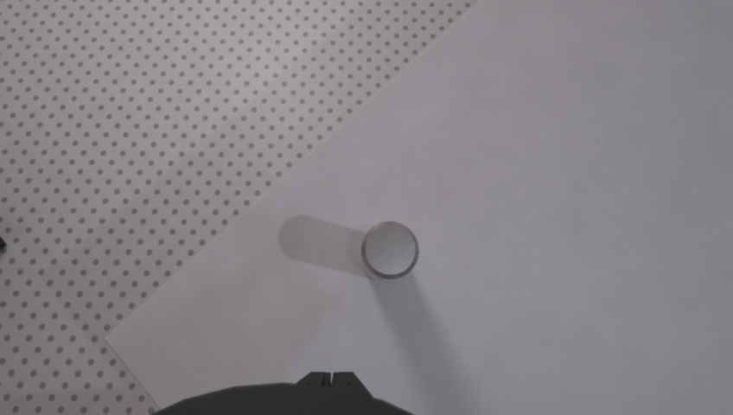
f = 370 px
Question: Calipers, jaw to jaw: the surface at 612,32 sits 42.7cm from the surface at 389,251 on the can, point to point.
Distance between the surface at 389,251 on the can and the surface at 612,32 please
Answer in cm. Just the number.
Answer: 42.7

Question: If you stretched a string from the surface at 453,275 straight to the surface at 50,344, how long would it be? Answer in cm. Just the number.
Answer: 116

